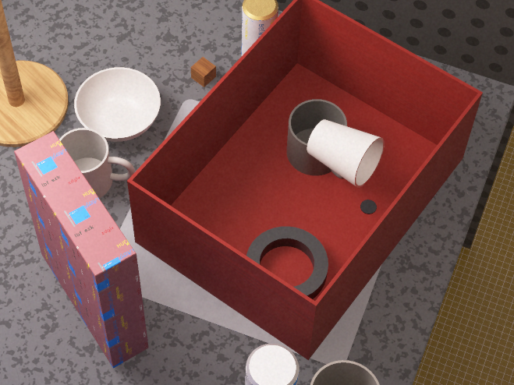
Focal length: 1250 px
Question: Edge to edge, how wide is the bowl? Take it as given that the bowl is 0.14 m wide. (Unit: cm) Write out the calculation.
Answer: Real span ≈ 14.0 cm (your figure)
Answer: 14.0 cm
